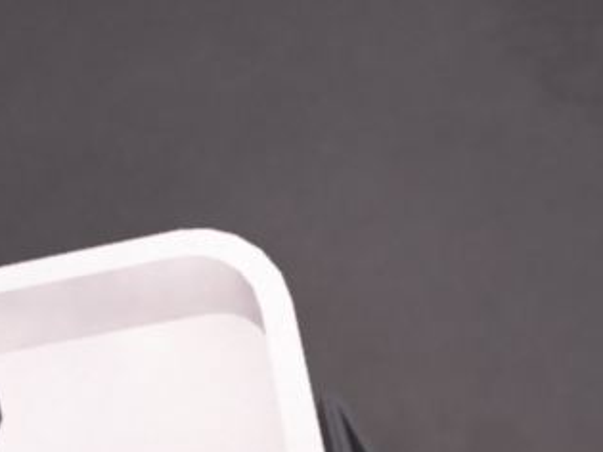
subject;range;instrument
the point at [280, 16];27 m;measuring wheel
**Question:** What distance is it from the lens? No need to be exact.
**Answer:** I think there's been a mix-up: it looks like 27 cm, not 27 m.

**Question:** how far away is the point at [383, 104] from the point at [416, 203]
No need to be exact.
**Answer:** 5 cm

